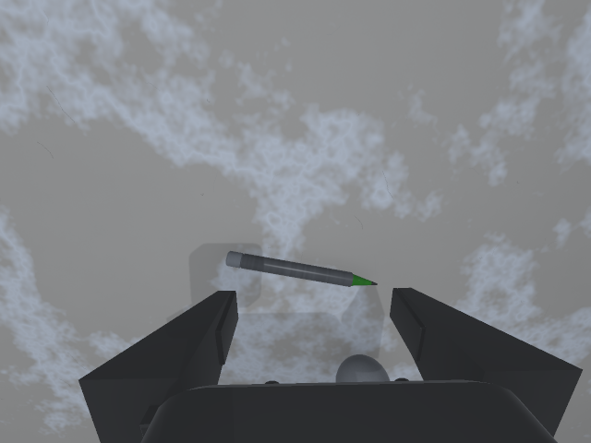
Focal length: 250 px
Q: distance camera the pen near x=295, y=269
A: 5.9 inches
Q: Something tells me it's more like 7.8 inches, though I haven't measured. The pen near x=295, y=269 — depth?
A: 5.9 inches
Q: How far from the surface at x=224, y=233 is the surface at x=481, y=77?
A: 6.3 inches
